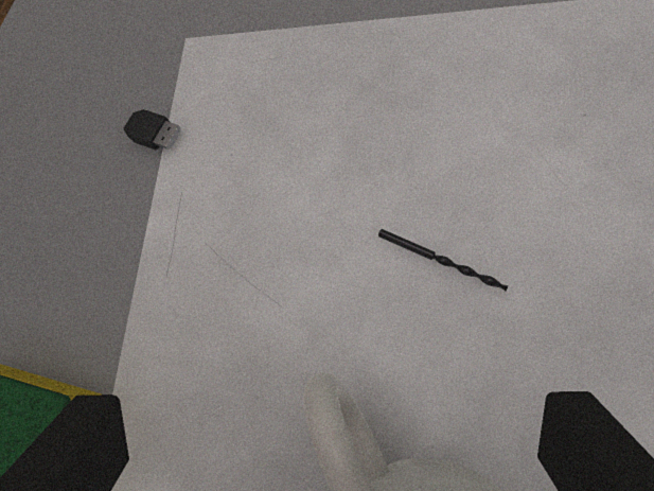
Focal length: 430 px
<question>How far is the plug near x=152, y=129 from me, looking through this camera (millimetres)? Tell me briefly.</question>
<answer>Depth: 232 mm.</answer>
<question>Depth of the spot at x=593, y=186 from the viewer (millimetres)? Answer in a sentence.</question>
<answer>The depth is 188 mm.</answer>
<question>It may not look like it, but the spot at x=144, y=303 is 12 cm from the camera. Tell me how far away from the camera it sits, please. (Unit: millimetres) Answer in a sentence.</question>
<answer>That's 120 mm.</answer>
